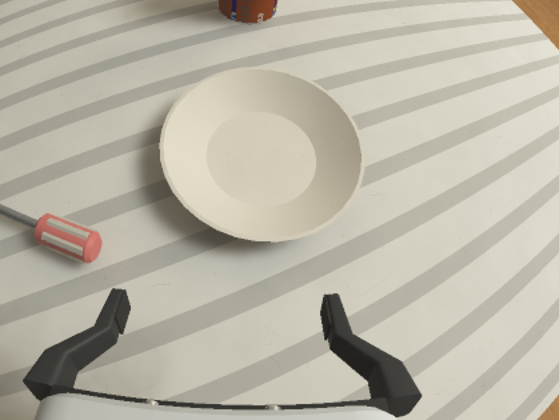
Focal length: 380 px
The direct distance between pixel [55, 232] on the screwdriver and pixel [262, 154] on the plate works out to 17 cm.
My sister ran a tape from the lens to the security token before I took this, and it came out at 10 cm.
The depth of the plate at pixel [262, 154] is 30.1 cm.
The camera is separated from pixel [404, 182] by 31.7 cm.
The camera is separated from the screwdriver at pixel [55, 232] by 22.6 cm.
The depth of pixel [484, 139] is 35.8 cm.
